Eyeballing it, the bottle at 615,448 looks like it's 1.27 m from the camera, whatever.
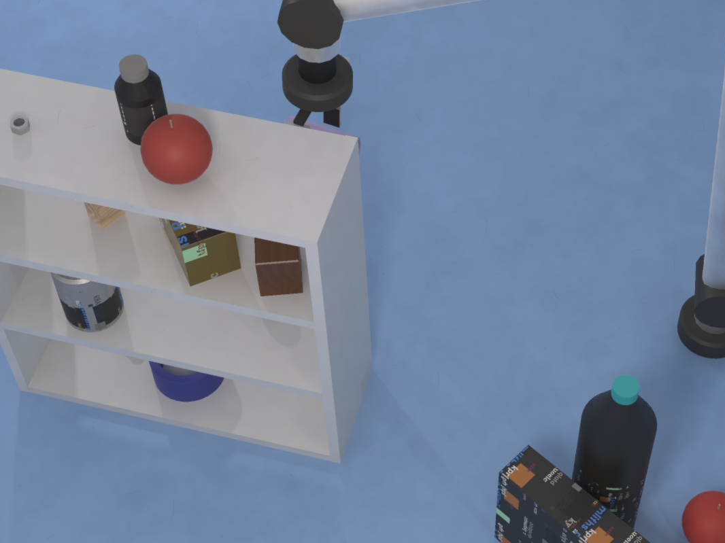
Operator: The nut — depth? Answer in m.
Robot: 1.66
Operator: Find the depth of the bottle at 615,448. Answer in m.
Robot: 1.68
